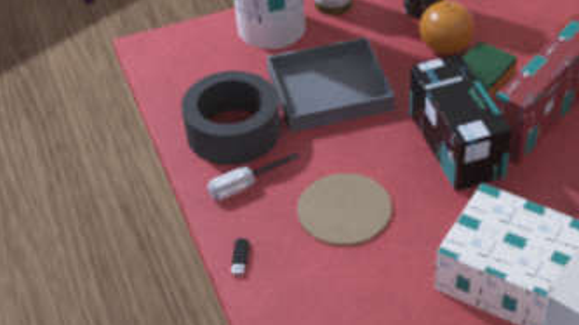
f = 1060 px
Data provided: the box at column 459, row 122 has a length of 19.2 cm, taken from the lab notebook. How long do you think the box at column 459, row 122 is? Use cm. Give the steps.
True size = 19.2 cm (given)
So the length is 19.2 cm.
